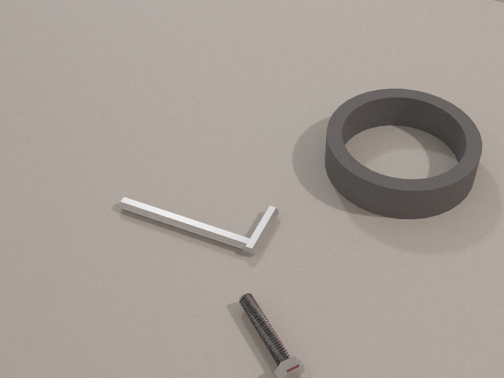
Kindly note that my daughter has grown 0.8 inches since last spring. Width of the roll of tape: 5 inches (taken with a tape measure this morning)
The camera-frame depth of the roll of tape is 22.4 inches.
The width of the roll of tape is 5 inches.
